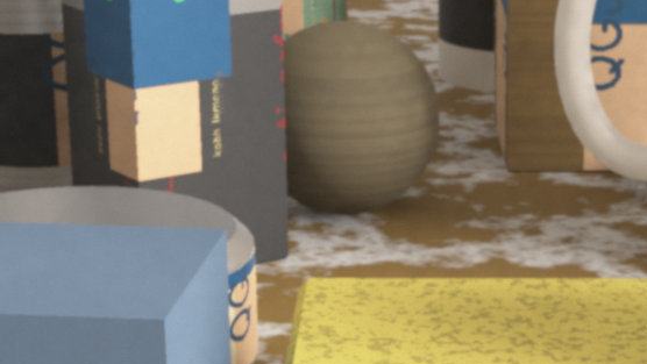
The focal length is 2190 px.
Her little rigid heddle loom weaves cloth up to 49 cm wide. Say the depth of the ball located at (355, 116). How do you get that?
Real size ≈ 4.6 cm
Endpoints: (286, 119), (439, 115)
Size in pixels = √((439 − 286)² + (119 − 115)²) = 153 px
Distance from the camera = focal length × real size ÷ size in pixels = 2190 × 4.6 ÷ 153 = 65.8 cm
